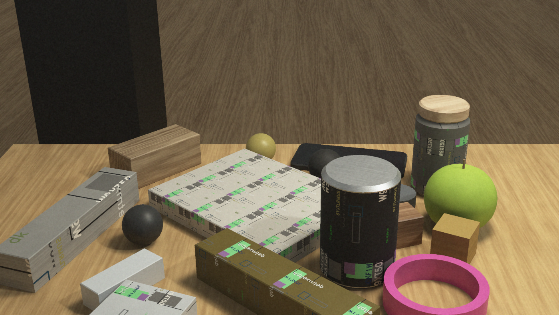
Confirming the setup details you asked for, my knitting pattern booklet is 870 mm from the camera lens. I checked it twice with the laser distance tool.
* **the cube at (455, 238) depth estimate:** 671 mm
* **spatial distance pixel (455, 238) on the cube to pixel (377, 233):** 94 mm
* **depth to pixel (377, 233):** 627 mm
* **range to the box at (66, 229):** 687 mm
